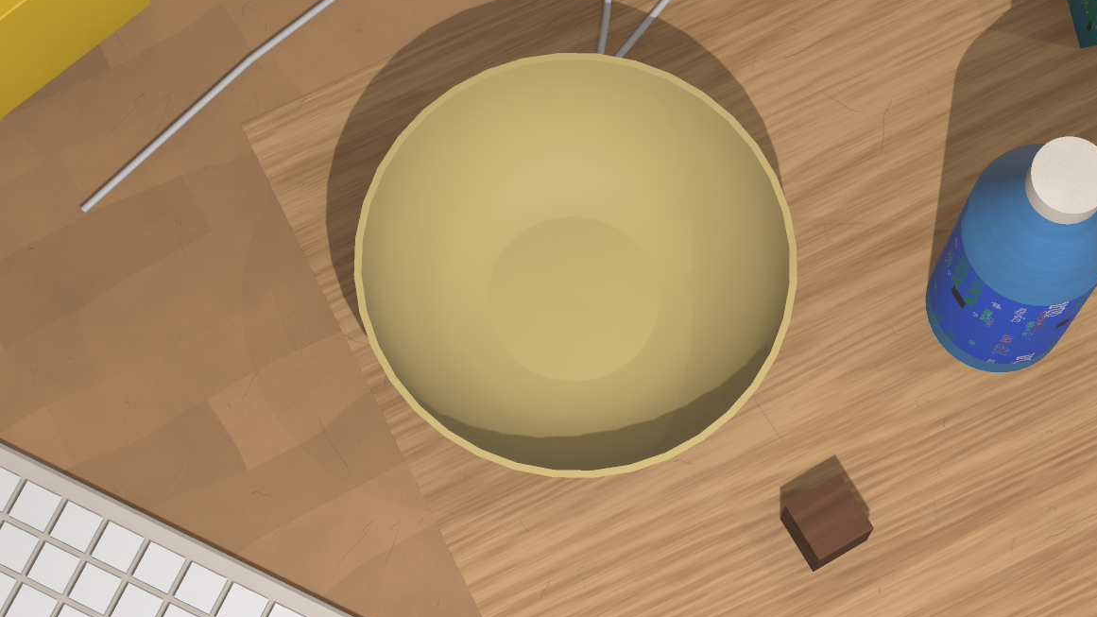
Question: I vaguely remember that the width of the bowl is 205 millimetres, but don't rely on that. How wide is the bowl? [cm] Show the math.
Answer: Distance from the camera: about 121.6 cm
Edge pixels: (354, 265), (796, 265)
Size in pixels = 796 - 354 = 442 px
Focal length: about 3010 px
Real size = distance from the camera * size in pixels / focal length = 121.6 * 442 / 3010 = 17.9 cm
